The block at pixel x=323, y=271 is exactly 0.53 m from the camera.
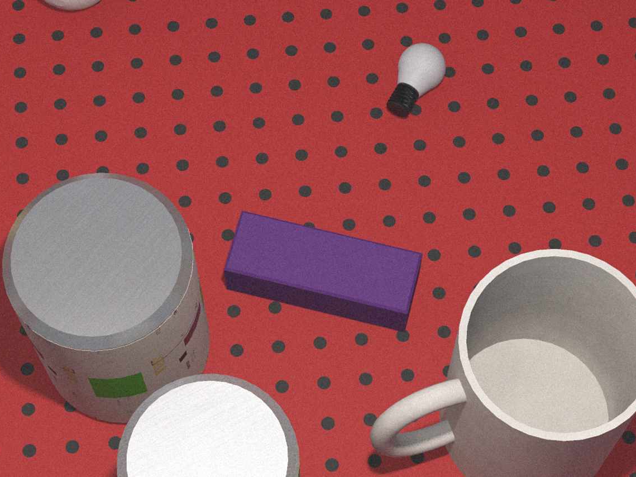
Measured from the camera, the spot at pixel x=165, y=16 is 0.59 m away.
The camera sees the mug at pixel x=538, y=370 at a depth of 0.53 m.
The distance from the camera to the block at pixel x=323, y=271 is 0.53 m.
